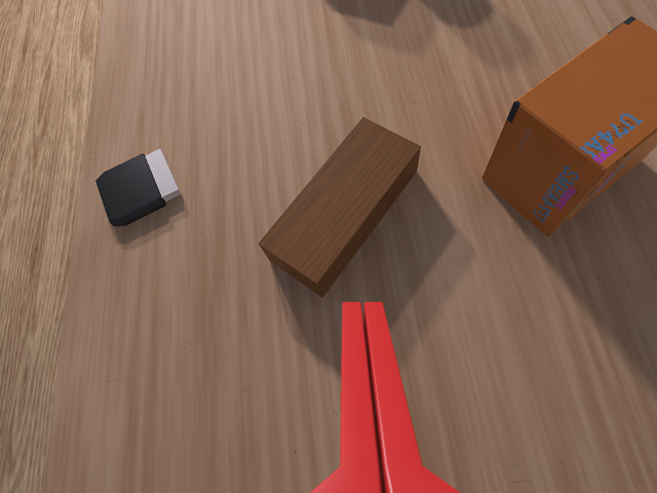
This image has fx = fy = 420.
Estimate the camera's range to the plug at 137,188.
The z-distance from the camera to the plug at 137,188 is 24.3 cm.
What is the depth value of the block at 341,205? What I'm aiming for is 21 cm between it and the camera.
The camera is separated from the block at 341,205 by 20.6 cm.
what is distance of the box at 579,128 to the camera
The box at 579,128 sits 16.6 cm from the camera.
